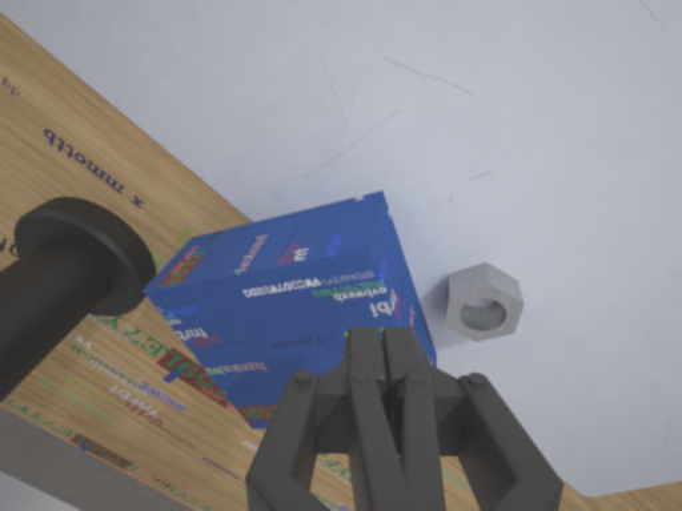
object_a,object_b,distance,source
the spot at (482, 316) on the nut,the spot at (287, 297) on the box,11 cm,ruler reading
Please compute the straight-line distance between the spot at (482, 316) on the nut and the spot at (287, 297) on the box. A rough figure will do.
11 cm
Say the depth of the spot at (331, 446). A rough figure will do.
9 cm
